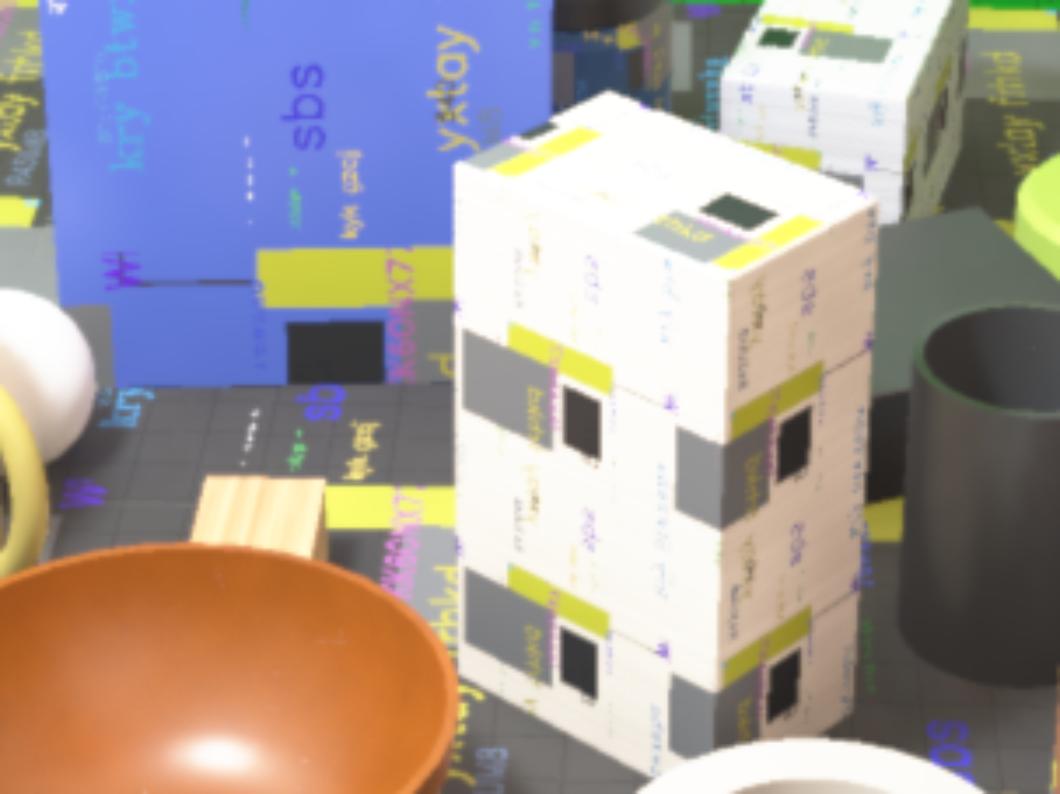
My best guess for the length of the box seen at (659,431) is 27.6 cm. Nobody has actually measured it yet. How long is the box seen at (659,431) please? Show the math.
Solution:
Distance: about 94.1 cm
Endpoints: (666, 117), (666, 771)
Size in pixels = 771 - 117 = 654 px
Focal length: about 3500 px
Real size = distance * size in pixels / focal length = 94.1 * 654 / 3500 = 17.6 cm
